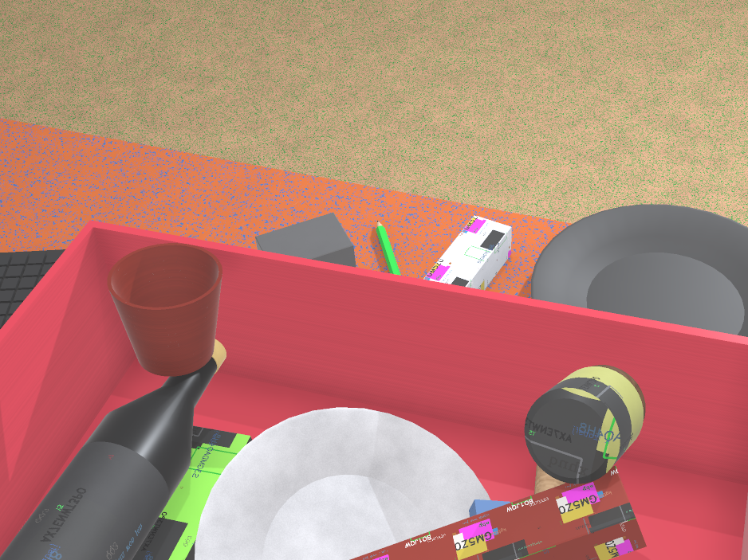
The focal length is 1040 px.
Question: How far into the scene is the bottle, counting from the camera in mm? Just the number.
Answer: 737

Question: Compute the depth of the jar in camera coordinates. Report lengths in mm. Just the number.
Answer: 700

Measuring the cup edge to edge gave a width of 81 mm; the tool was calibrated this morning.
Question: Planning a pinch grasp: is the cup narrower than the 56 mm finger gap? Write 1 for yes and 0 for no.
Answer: 0

